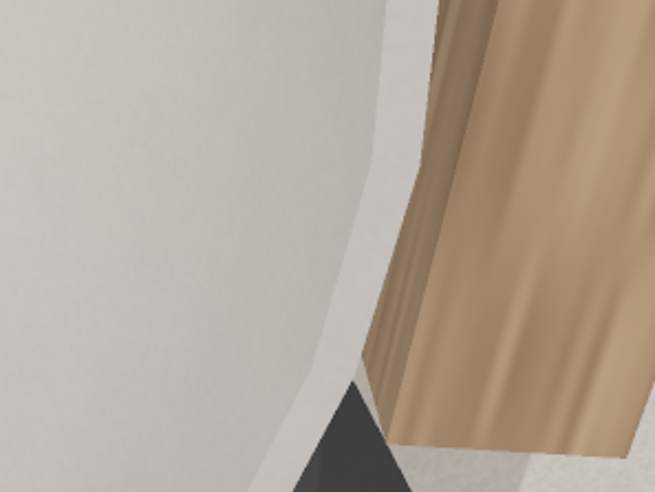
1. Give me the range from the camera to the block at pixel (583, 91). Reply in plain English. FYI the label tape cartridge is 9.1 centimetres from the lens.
Roughly 10.8 centimetres.
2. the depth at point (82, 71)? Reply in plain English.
Roughly 10.7 centimetres from the viewpoint.
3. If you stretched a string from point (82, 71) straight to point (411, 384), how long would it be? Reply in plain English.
About 4 centimetres apart.
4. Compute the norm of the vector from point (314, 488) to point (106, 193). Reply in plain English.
6.6 centimetres
